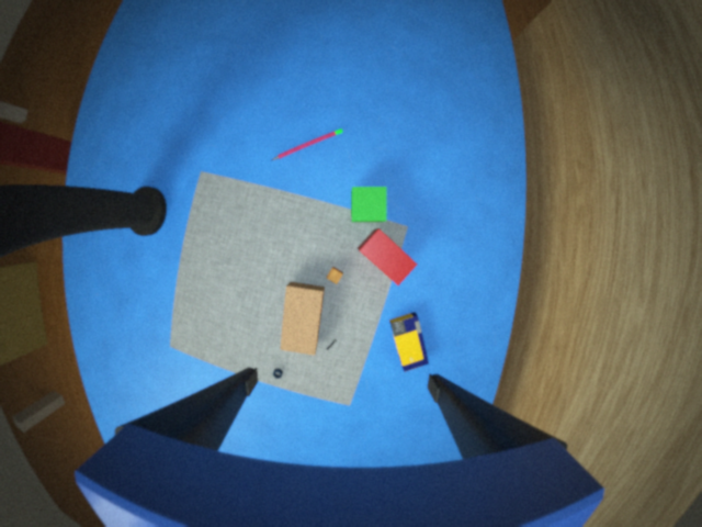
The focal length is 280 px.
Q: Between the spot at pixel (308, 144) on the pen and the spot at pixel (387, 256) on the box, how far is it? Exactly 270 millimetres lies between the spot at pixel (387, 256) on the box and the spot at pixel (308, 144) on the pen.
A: 270 millimetres
